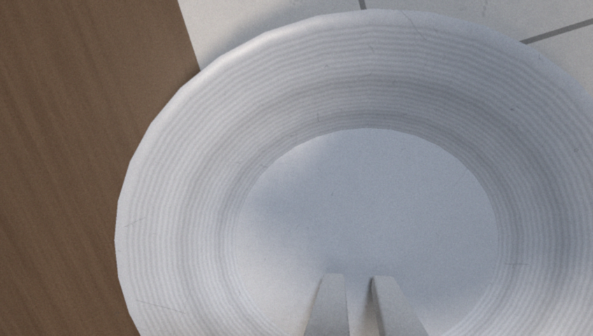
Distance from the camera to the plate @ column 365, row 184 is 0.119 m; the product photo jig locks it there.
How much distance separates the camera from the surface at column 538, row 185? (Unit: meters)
0.109

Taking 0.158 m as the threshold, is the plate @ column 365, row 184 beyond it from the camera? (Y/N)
N

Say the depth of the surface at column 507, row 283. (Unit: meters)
0.124

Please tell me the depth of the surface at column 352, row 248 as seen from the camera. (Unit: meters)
0.126

